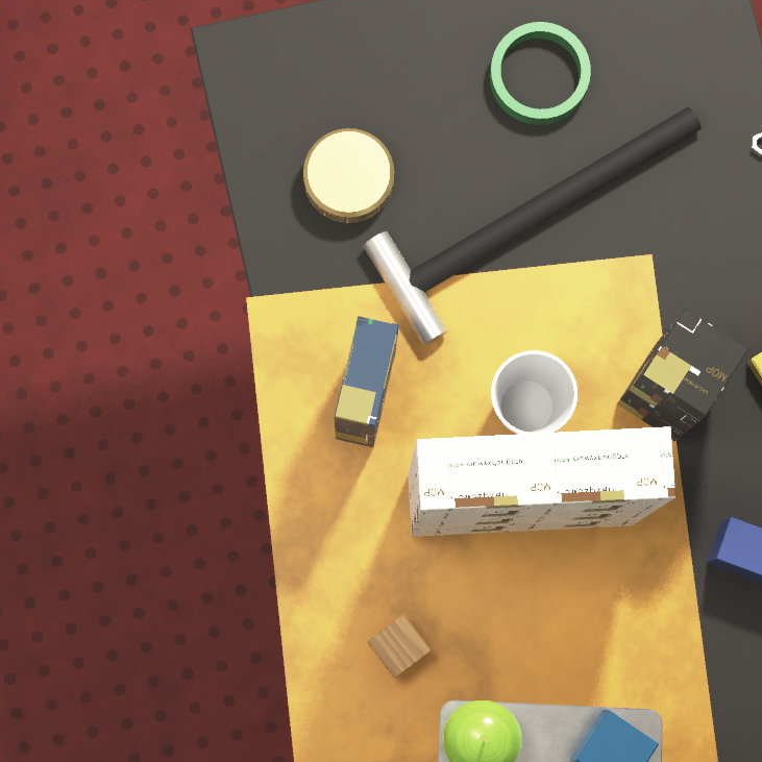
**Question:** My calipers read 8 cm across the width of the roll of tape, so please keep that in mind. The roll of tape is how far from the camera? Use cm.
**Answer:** 188

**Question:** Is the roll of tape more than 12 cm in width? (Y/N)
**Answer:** N

